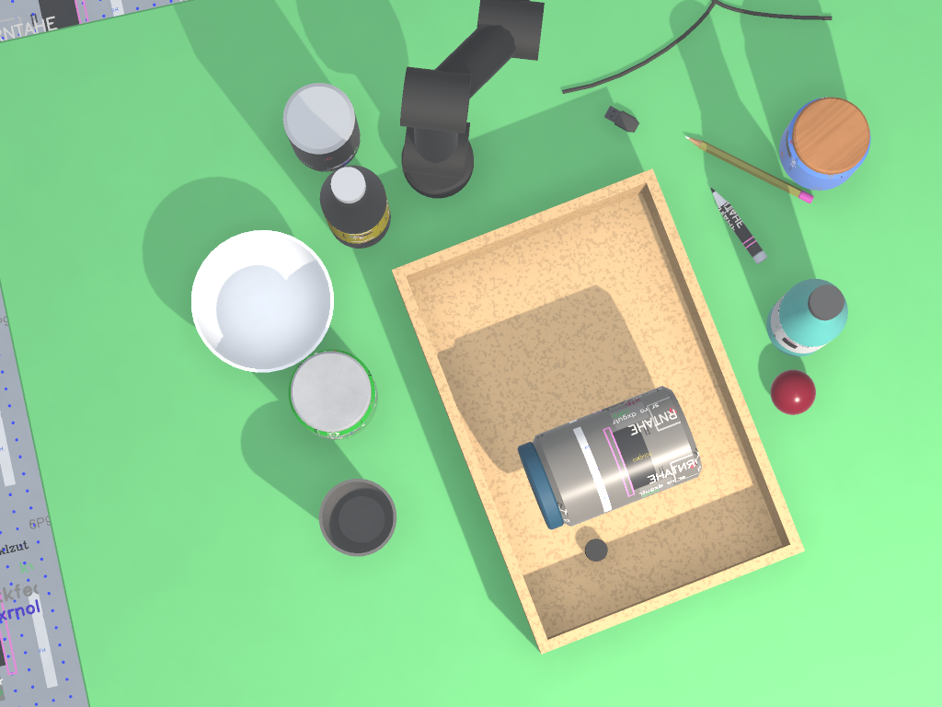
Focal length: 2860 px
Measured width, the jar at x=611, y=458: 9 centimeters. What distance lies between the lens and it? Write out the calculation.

Real size: about 9.0 cm (your figure)
Edges: (593, 413), (628, 503)
Size in the image = sqrt((628 - 593)^2 + (503 - 413)^2) = 97 px
Depth = focal length * real size / size in the image = 2860 * 9.0 / 97 = 265.4 cm
